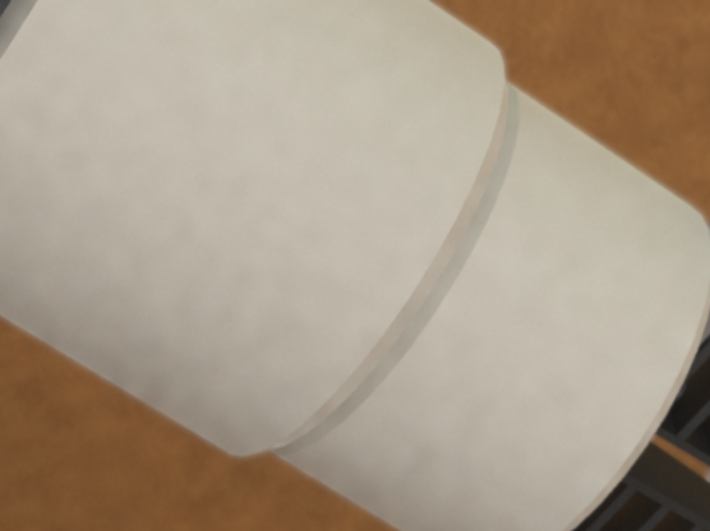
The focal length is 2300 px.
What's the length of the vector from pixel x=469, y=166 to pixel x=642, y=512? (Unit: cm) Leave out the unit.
7.7
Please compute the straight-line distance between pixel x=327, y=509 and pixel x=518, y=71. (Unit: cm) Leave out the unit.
27.6
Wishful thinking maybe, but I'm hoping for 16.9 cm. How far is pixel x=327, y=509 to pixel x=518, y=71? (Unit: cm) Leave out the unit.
27.6
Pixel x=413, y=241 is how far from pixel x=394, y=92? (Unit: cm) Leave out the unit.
2
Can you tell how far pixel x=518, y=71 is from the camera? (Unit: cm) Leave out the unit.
85.4
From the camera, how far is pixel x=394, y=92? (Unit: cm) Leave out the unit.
30.9
